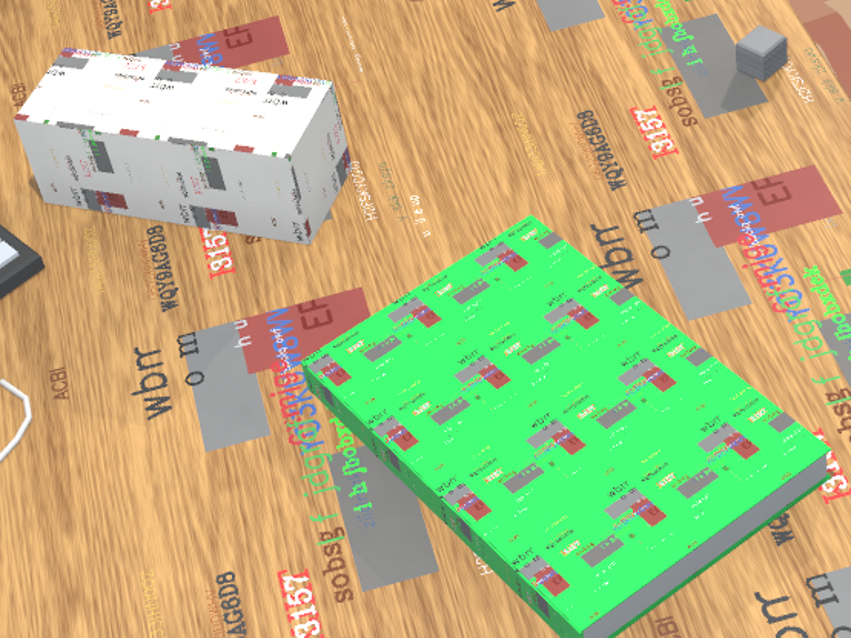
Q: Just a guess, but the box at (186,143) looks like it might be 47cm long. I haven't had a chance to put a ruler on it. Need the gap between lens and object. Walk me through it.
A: Physical size ≈ 20.9 cm
Edge pixels: (16, 124), (350, 166)
Size in pixels = √((350 - 16)² + (166 - 124)²) = 337 px
Focal length ≈ 2000 px
Distance from the camera = focal length · physical size / size in pixels = 2000 · 20.9 / 337 = 124.0 cm
